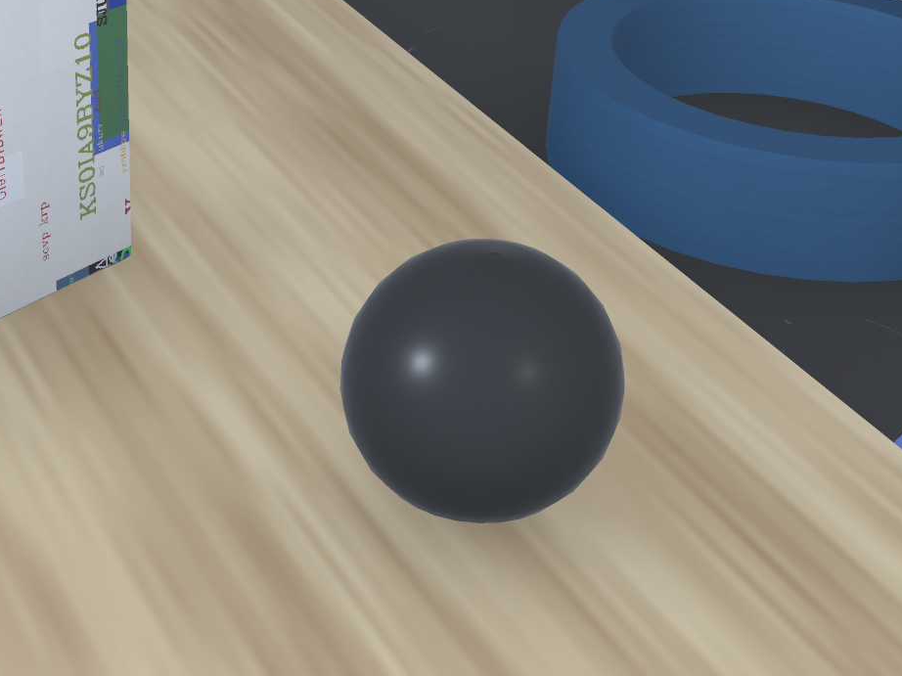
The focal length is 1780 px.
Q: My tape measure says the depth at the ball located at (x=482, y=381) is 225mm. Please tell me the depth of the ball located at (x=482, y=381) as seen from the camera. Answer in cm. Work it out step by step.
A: Distance from the camera ≈ 22.5 cm (as stated)
So the depth is 22.5 cm.
